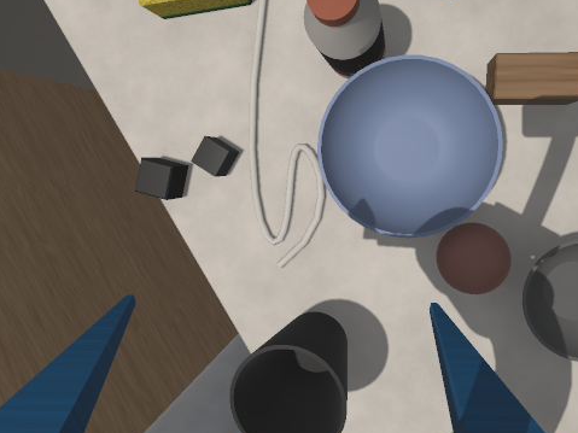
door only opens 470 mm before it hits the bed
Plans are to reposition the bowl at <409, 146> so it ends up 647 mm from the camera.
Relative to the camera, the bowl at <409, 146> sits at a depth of 372 mm.
